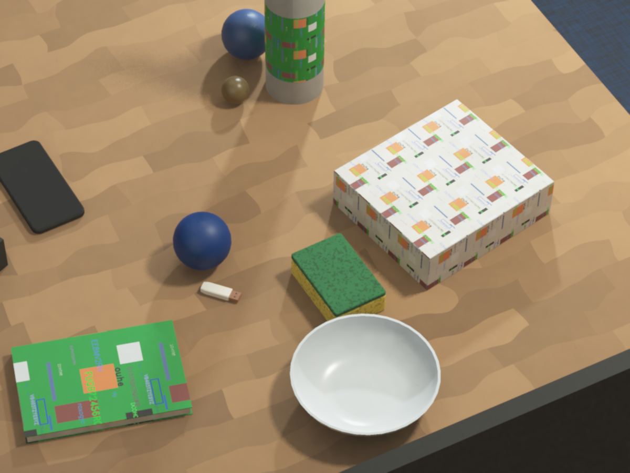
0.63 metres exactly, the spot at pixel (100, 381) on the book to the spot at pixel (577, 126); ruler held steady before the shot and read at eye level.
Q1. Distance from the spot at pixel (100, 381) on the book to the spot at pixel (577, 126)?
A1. Between the spot at pixel (100, 381) on the book and the spot at pixel (577, 126), the distance is 0.63 metres.

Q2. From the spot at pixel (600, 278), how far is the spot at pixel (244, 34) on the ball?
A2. The spot at pixel (244, 34) on the ball and the spot at pixel (600, 278) are 0.5 metres apart.

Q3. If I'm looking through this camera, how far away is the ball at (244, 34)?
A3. Relative to the camera, the ball at (244, 34) sits at a depth of 2.19 metres.

